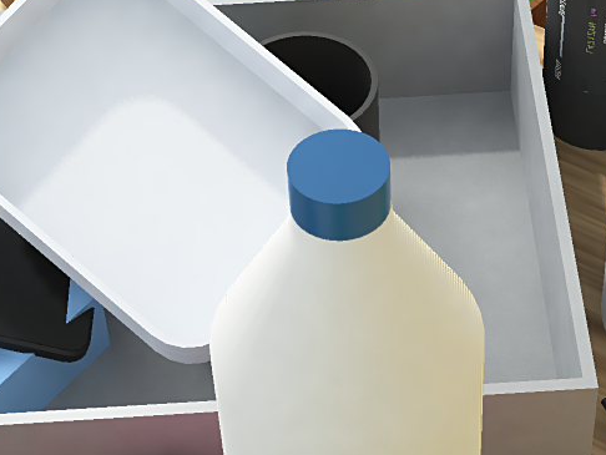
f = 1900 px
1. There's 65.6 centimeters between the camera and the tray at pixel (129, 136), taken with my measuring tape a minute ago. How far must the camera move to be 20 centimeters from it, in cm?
45.6 centimeters
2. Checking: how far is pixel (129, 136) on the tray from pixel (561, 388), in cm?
Around 17.4 centimeters
